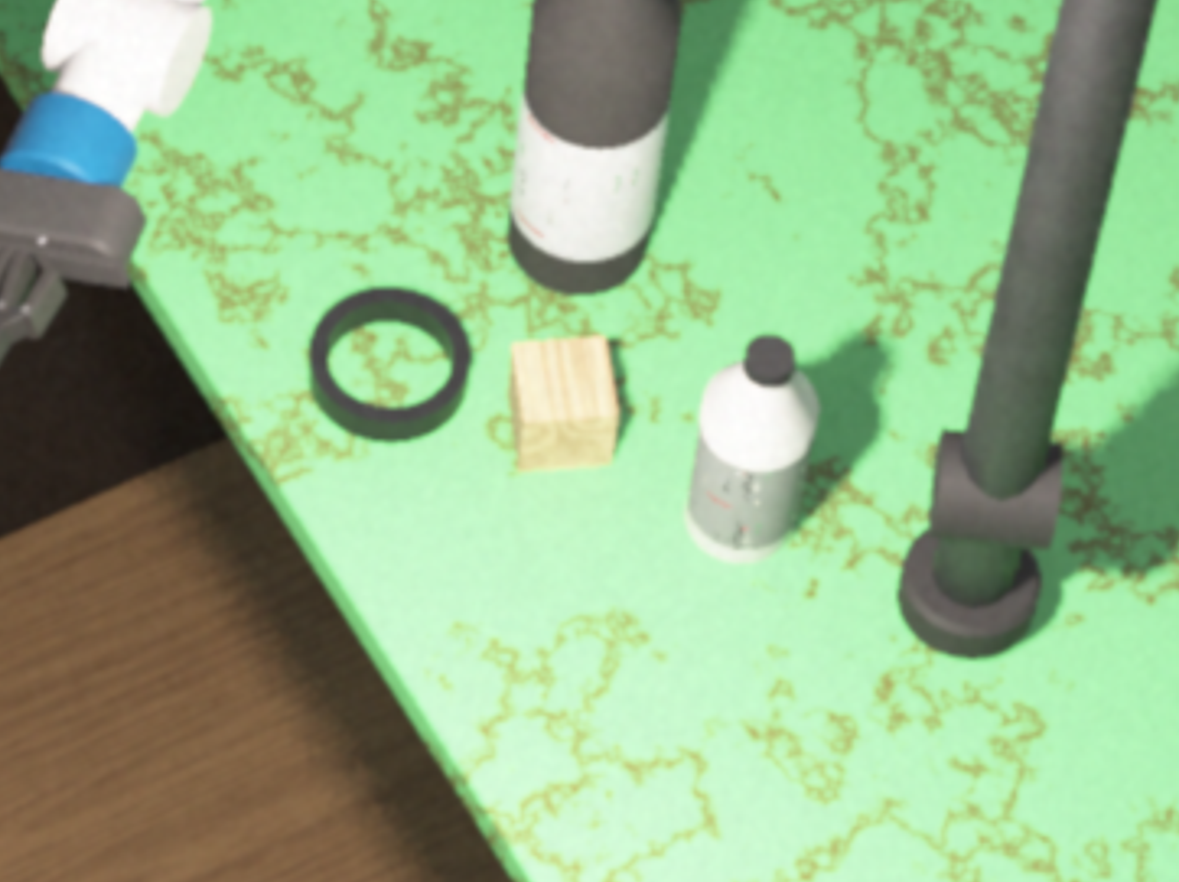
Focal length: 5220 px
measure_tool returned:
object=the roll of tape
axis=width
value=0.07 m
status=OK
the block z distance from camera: 2.25 m
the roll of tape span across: 0.07 m
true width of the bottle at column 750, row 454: 0.04 m
